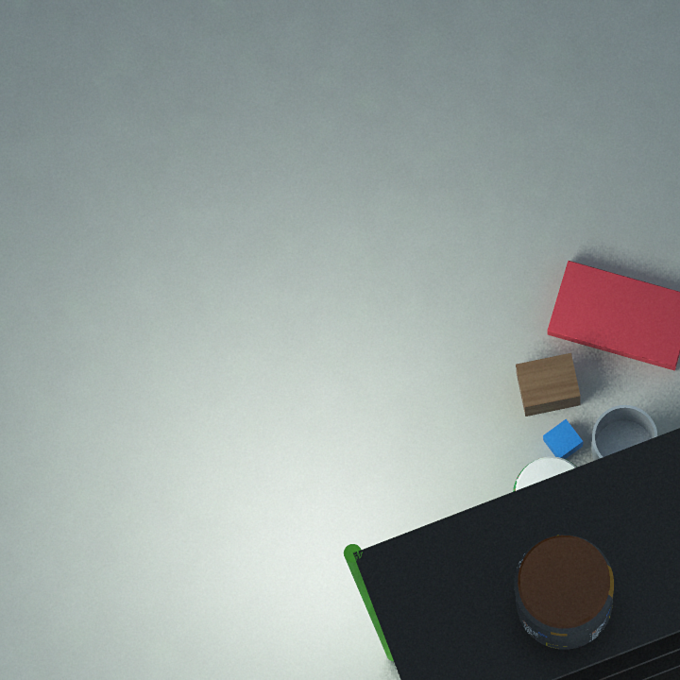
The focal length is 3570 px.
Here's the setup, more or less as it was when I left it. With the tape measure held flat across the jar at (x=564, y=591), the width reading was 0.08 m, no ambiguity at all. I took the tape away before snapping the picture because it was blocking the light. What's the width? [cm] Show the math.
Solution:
Real size = 8.0 cm (given)
So the width is 8.0 cm.
